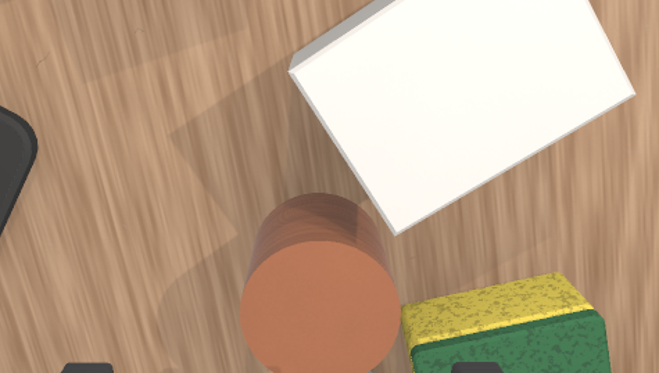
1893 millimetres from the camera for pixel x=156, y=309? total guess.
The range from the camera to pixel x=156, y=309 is 220 millimetres.
